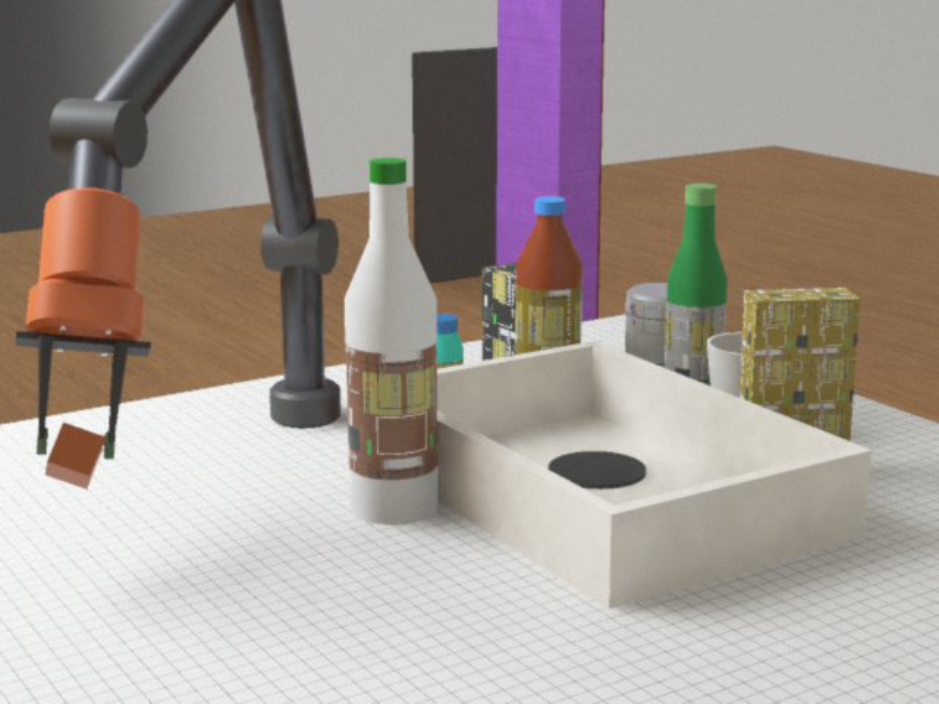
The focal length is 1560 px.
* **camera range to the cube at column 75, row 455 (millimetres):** 1154
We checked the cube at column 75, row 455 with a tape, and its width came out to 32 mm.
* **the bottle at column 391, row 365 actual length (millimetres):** 277
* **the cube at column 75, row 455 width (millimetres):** 32
